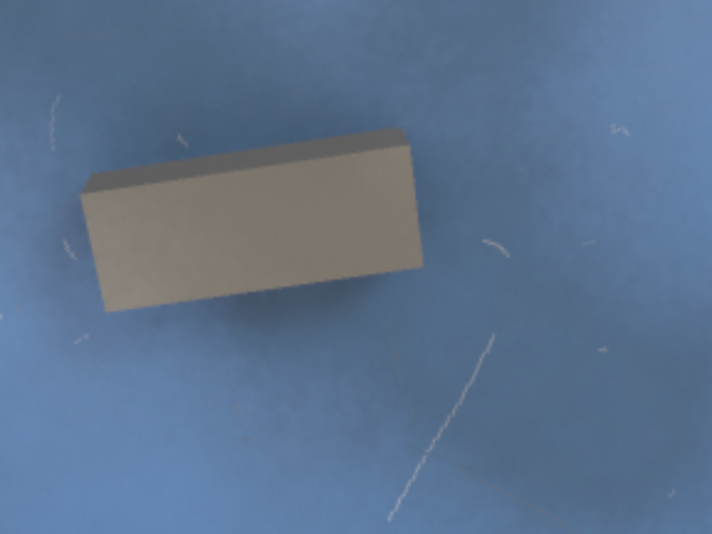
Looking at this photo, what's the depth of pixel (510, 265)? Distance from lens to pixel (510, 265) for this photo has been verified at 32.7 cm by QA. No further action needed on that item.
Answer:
32.7 cm from the camera.
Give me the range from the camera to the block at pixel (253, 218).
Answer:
29.7 cm from the camera.
